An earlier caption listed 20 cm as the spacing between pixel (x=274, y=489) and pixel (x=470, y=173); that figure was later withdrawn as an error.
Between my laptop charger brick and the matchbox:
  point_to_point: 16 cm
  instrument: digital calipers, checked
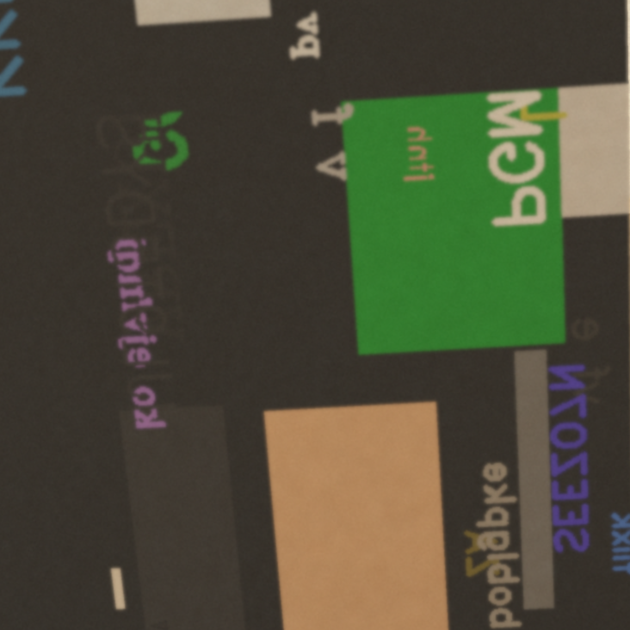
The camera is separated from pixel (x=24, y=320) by 31.1 cm.
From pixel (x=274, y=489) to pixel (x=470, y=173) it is 6.3 cm.
